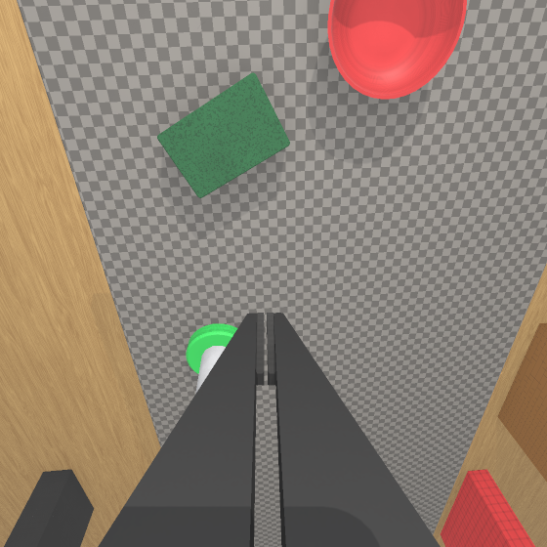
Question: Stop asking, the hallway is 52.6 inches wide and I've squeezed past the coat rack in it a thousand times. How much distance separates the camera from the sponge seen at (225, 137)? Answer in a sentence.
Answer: In camera coordinates, the sponge seen at (225, 137) has a depth of 12.6 inches.

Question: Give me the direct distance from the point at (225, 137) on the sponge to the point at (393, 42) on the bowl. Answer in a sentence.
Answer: The Euclidean distance from the point at (225, 137) on the sponge to the point at (393, 42) on the bowl measures 7.1 inches.

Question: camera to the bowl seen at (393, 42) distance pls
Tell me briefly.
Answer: The depth of the bowl seen at (393, 42) is 12.3 inches.

